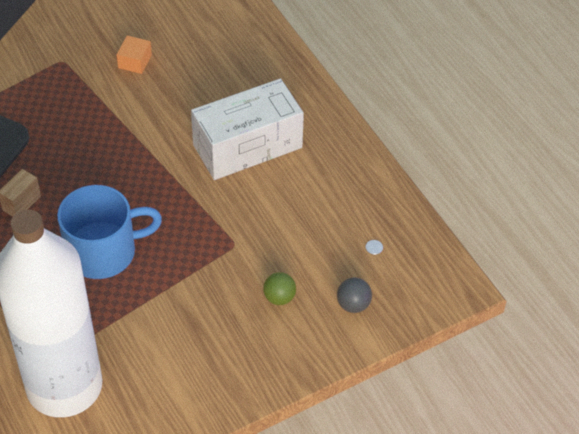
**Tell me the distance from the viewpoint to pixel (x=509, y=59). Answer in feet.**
10

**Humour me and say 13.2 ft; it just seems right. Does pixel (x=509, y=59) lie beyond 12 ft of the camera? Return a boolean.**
False

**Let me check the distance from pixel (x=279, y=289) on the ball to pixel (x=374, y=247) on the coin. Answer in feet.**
0.5

